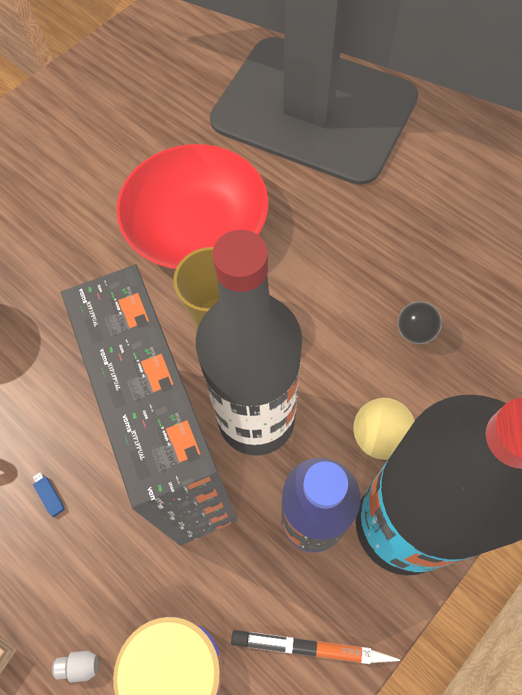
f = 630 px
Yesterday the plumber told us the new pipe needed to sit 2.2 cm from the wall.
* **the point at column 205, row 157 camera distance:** 71.6 cm.
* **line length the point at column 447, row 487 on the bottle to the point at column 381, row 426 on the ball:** 22.2 cm.
